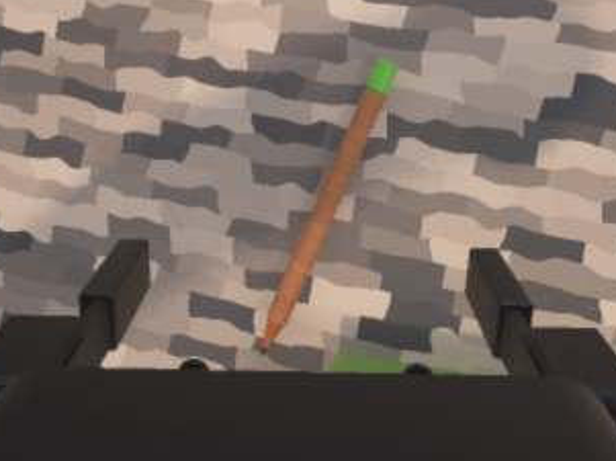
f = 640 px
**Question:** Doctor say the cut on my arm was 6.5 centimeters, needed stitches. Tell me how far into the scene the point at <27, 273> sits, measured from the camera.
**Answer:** Depth: 31 centimeters.

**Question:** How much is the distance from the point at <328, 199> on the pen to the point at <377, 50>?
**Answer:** It's about 7 centimeters.

